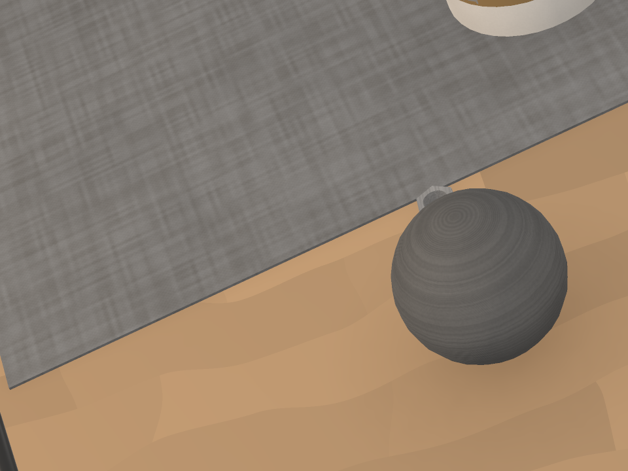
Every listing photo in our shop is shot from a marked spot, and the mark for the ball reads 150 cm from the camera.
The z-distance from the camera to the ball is 150 cm.
